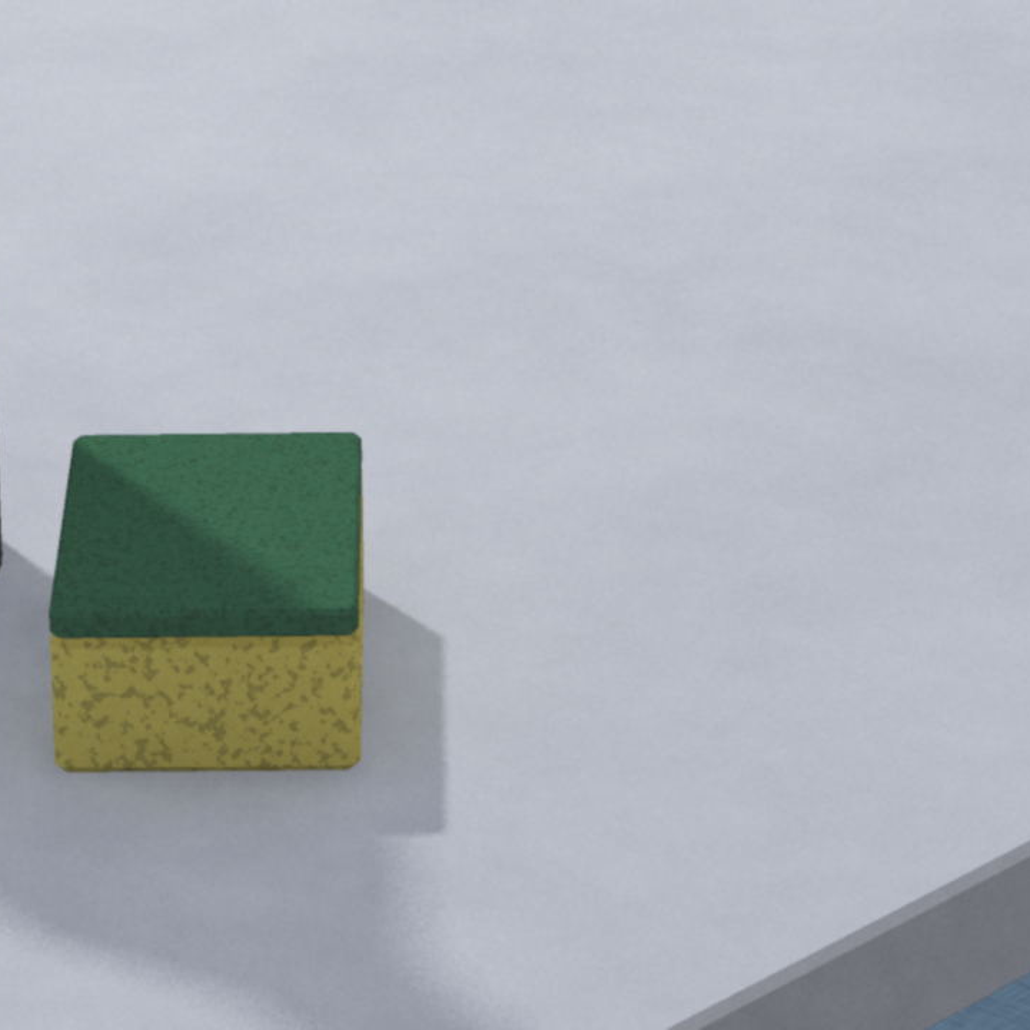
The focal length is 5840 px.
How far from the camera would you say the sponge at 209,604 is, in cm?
117.4

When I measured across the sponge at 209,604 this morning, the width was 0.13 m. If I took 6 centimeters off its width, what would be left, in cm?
7

